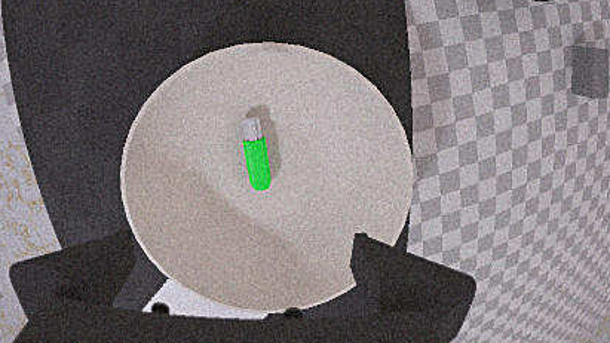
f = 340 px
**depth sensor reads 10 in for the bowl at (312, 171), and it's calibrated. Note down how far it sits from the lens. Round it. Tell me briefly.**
That's 10 in.

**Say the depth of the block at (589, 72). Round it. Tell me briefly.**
That's 9 in.

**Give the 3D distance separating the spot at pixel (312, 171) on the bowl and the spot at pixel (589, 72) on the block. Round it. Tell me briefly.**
Straight line: 11 in.

